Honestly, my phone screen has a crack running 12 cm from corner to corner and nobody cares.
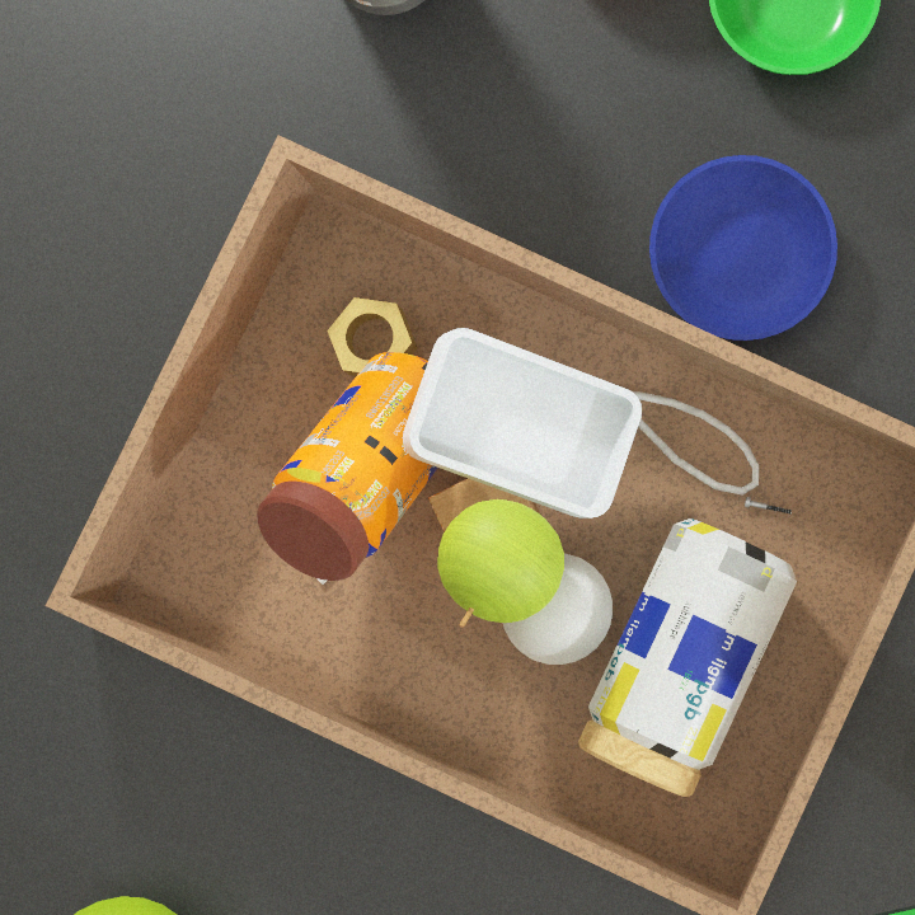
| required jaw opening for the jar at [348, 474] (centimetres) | 5.9 |
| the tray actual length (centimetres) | 11 |
